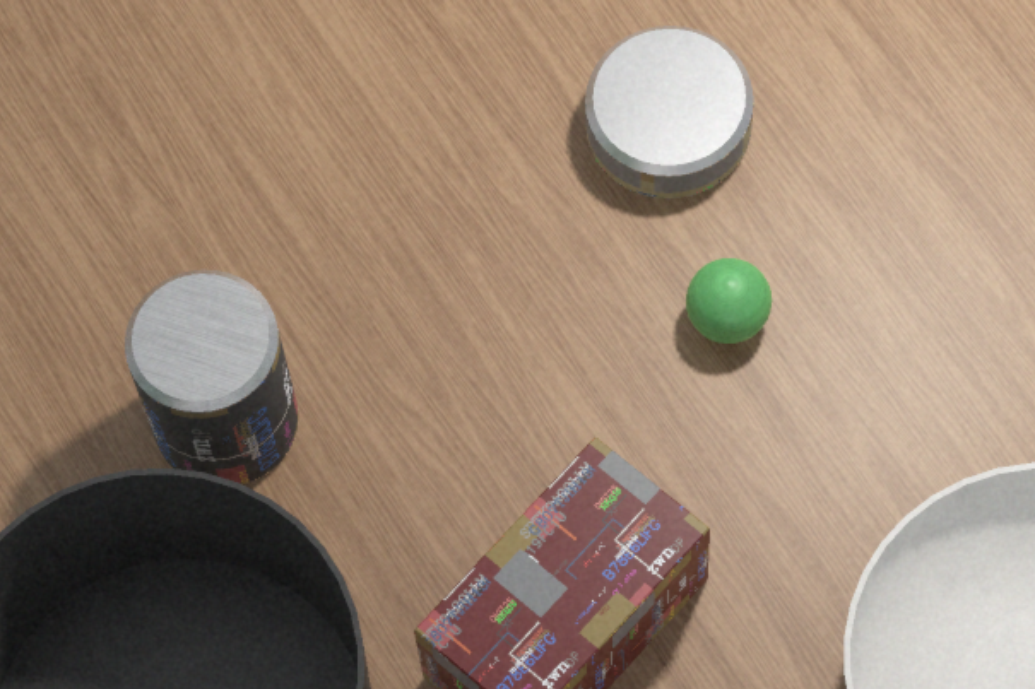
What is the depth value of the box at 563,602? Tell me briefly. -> The box at 563,602 sits 1.62 m from the camera.
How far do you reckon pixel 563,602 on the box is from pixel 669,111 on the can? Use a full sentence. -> Measured in 3D, the distance from pixel 563,602 on the box to pixel 669,111 on the can is 0.28 m.
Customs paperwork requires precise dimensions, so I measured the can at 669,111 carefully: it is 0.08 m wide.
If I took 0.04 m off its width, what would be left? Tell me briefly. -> It works out to 0.04 m.
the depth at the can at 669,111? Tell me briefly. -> The depth of the can at 669,111 is 1.67 m.
